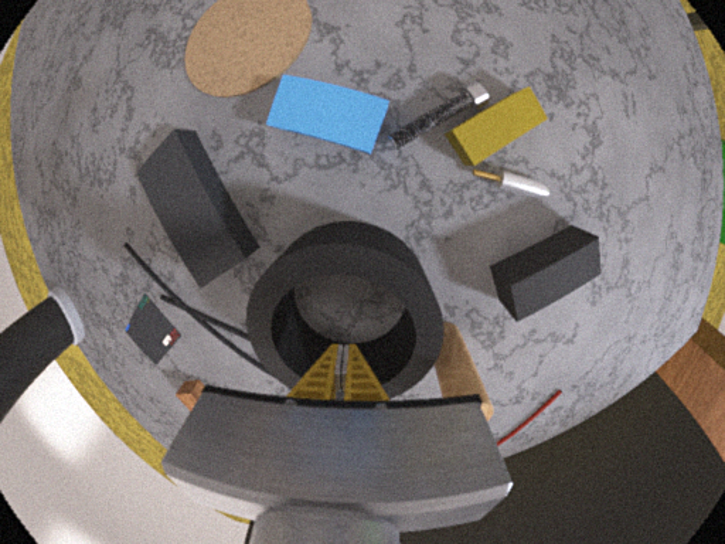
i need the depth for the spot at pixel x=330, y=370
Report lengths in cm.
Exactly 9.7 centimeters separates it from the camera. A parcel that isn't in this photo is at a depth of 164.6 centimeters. 9.7 centimeters
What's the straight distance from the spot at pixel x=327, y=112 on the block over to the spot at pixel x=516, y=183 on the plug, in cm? Approximately 9.4 centimeters
